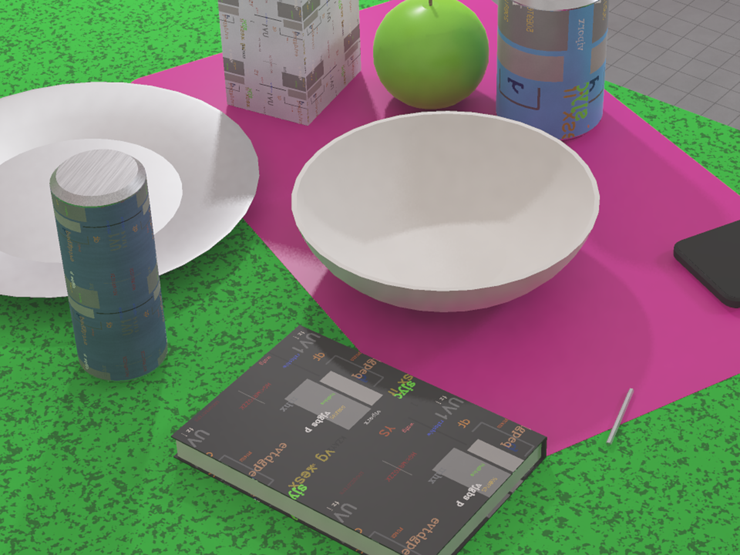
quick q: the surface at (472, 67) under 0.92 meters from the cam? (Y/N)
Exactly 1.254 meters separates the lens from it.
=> N
